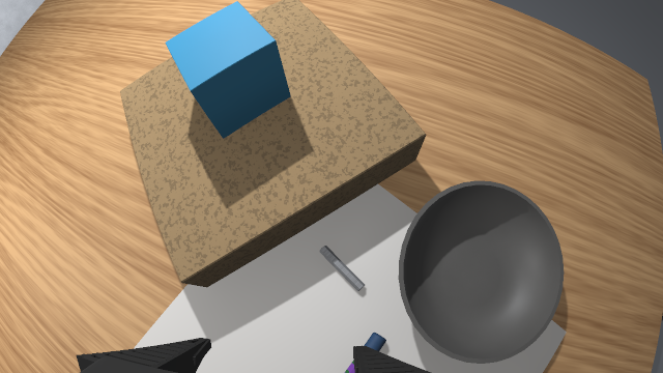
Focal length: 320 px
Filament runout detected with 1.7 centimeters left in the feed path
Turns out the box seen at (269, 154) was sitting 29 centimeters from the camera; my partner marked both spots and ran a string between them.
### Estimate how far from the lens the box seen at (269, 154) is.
29 centimeters

